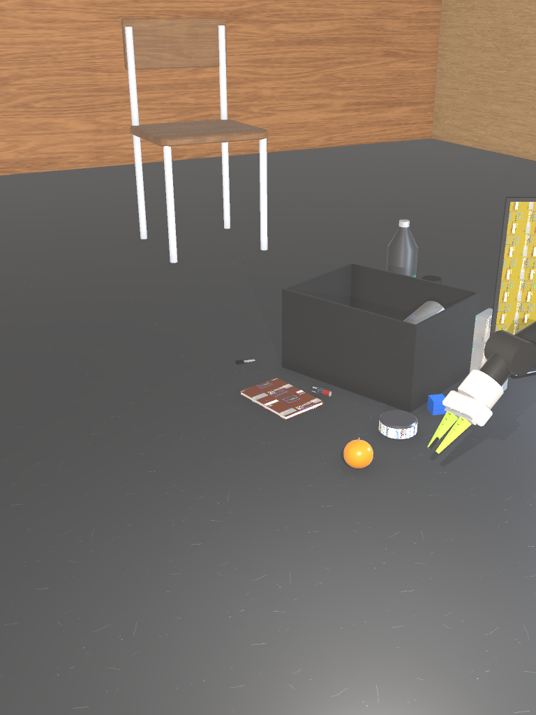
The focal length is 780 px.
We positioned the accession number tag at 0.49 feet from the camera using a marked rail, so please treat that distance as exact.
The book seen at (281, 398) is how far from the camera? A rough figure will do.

6 feet

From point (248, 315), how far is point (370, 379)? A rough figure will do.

2 feet

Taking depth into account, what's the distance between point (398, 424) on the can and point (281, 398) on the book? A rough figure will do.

1 foot

